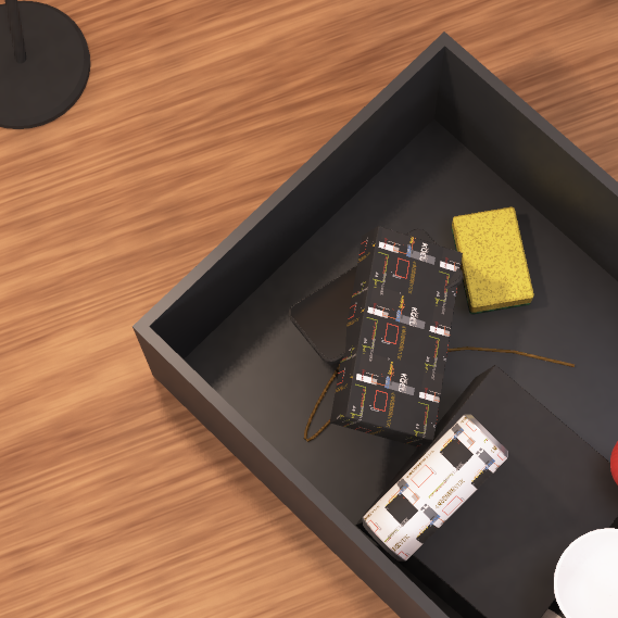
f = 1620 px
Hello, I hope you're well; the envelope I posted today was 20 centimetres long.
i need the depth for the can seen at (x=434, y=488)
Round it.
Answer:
138 centimetres.
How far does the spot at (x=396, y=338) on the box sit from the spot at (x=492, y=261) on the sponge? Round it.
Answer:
18 centimetres.
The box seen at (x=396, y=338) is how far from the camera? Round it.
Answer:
145 centimetres.
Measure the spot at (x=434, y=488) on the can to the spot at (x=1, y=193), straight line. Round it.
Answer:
56 centimetres.
